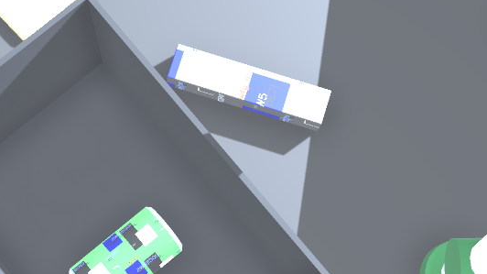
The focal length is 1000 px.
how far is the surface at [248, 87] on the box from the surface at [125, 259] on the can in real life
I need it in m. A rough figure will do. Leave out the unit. 0.26
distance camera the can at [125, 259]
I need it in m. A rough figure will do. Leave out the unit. 1.12
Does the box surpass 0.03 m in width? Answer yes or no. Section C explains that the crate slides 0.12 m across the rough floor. yes
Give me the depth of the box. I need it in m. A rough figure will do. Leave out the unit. 1.19
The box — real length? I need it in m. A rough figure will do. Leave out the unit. 0.19
